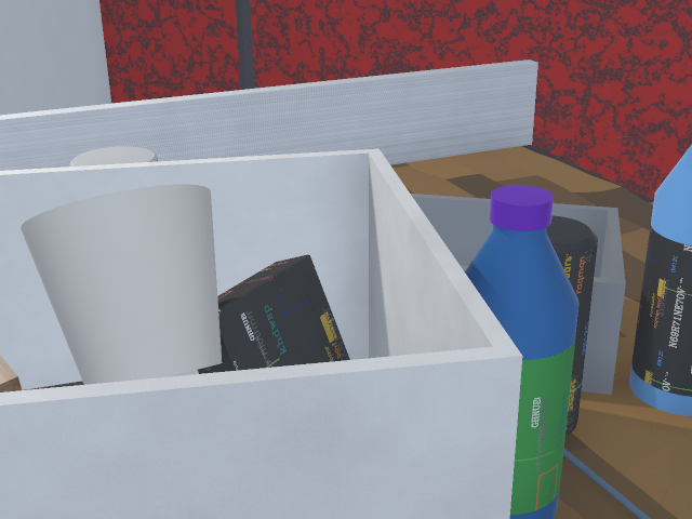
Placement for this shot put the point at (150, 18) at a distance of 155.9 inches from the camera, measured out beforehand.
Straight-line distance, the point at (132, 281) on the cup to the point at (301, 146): 26.4 inches.
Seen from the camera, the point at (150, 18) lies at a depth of 155.9 inches.
